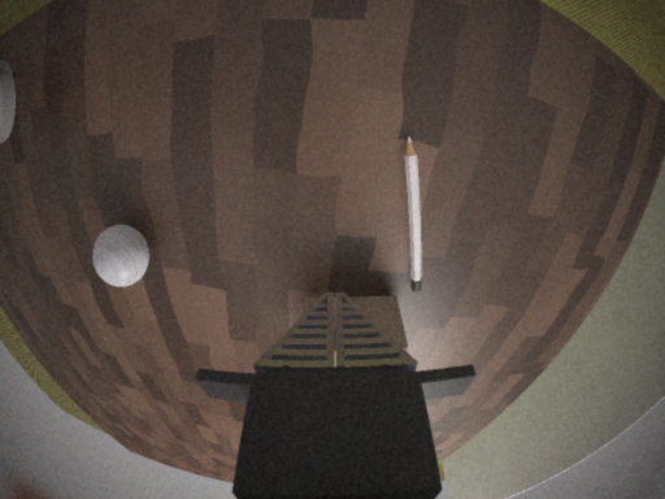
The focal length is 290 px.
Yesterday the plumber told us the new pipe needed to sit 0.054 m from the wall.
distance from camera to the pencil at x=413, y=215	0.177 m
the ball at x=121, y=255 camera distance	0.161 m
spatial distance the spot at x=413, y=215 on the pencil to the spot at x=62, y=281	0.381 m
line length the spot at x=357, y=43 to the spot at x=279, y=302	0.194 m
